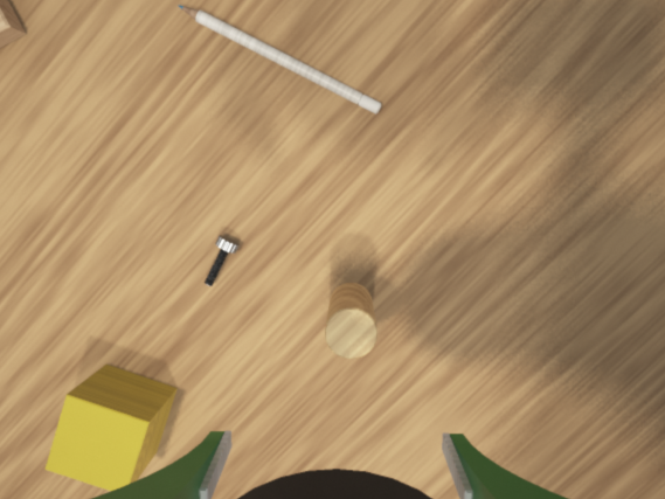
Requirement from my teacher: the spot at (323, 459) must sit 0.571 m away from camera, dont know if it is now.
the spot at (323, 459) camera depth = 0.353 m
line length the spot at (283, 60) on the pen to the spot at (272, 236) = 0.109 m
